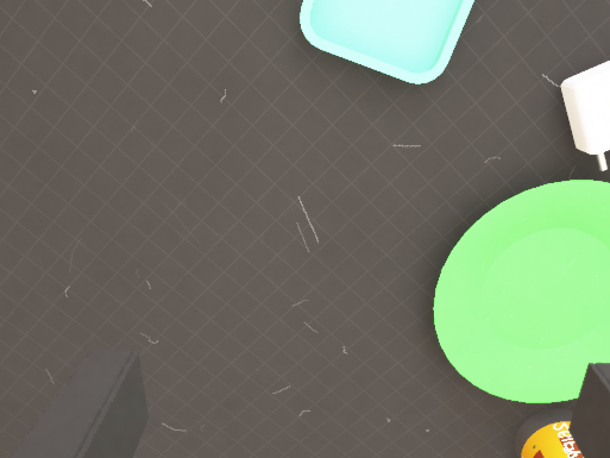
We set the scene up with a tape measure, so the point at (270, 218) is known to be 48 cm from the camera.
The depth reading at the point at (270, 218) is 48 cm.
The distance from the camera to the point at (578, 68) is 43.2 cm.
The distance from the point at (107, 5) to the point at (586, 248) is 45.8 cm.
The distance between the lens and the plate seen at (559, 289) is 49.2 cm.
